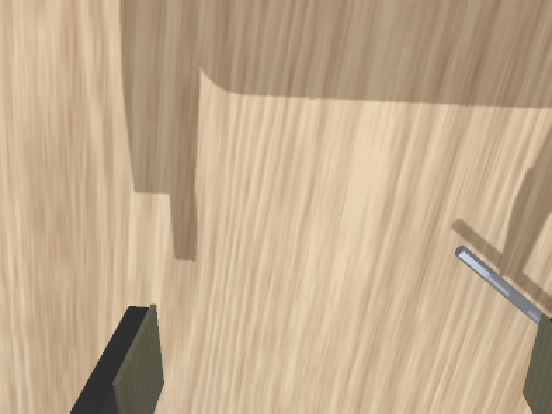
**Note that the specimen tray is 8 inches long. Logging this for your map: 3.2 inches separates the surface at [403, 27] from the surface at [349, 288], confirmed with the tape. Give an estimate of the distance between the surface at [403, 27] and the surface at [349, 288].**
3.2 inches

